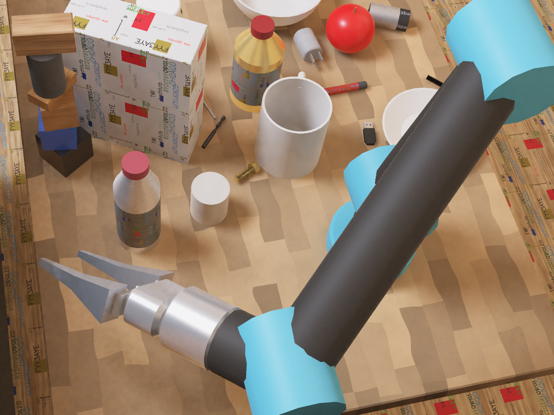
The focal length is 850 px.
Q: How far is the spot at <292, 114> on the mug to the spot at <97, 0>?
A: 307 mm
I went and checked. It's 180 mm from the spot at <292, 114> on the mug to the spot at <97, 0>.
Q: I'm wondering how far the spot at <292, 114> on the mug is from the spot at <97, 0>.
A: 180 mm
